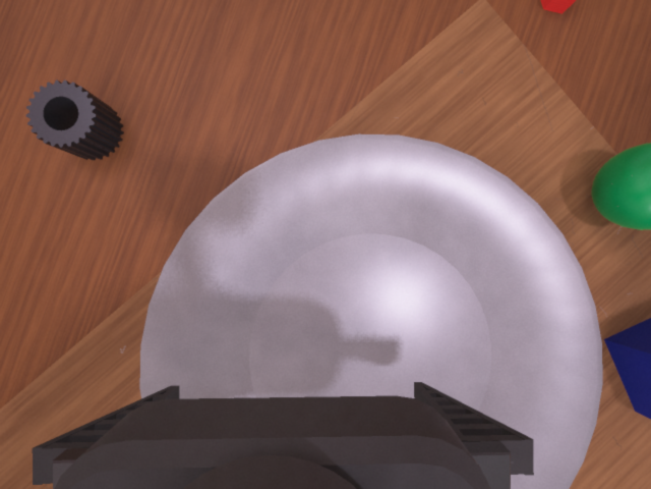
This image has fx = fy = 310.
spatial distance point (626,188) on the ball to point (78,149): 26 cm
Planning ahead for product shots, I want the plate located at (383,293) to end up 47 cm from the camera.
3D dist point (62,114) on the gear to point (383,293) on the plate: 19 cm
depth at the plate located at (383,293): 17 cm
